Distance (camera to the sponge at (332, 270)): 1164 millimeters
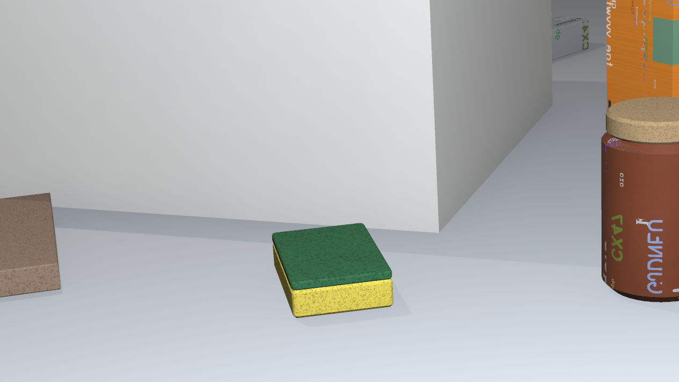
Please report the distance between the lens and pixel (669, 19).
1184 millimeters
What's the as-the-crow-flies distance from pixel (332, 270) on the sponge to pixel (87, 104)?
401 millimeters
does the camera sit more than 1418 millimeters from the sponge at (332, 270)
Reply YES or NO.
NO
